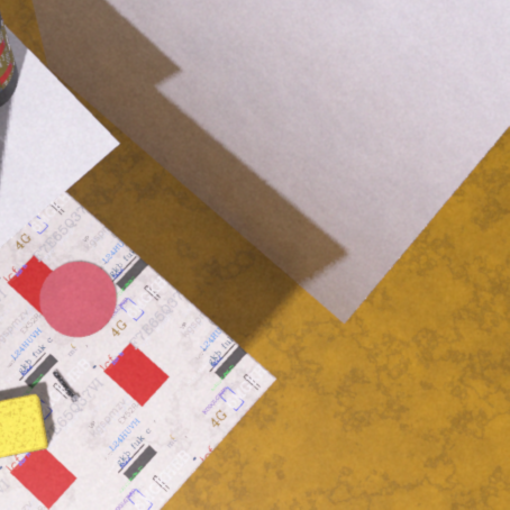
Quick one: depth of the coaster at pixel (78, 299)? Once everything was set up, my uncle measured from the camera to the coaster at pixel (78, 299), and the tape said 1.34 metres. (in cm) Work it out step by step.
Distance ≈ 134.0 cm (from the question)
So the depth is 134.0 cm.
